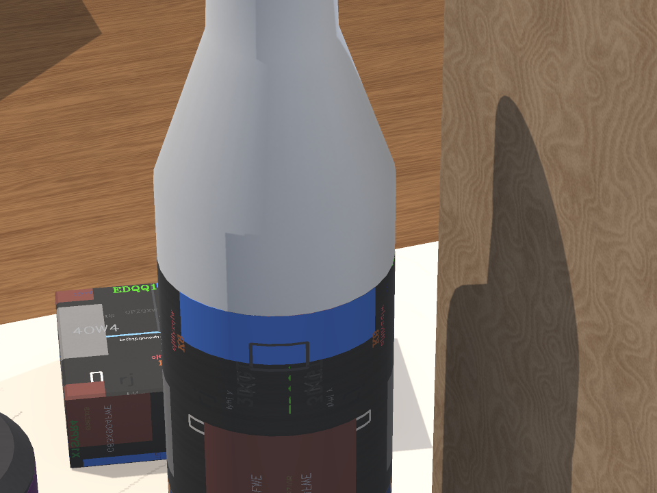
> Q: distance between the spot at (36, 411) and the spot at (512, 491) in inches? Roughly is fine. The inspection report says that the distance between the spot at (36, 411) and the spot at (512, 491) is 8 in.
8 in.
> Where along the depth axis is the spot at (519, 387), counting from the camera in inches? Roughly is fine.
25 in.
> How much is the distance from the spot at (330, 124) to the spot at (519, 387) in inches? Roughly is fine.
4 in.
